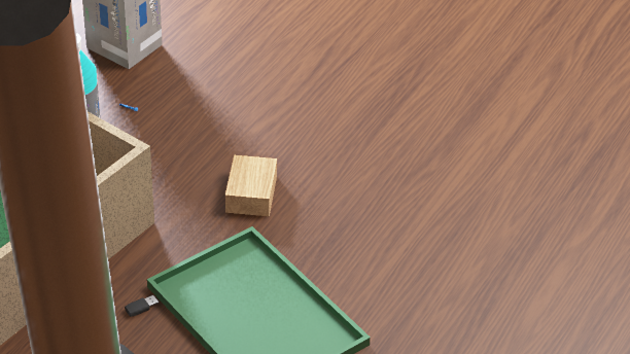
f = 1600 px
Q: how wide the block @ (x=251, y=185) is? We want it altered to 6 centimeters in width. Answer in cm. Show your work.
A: Depth ~ 190.3 cm
Endpoints: (227, 183), (273, 187)
Size in the image = sqrt((273 - 227)**2 + (187 - 183)**2) = 46 px
Real size = depth * size in the image / focal length = 190.3 * 46 / 1600 = 5.5 cm
